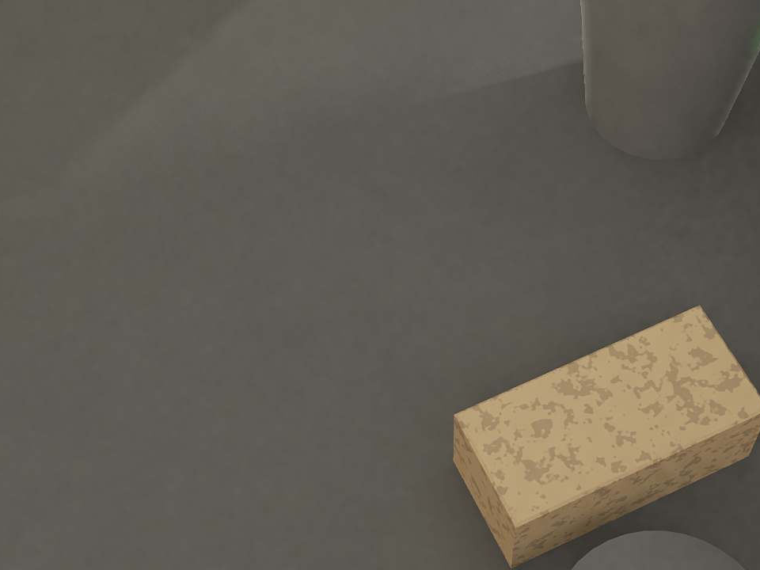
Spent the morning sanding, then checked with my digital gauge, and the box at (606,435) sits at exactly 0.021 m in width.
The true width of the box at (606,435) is 0.021 m.
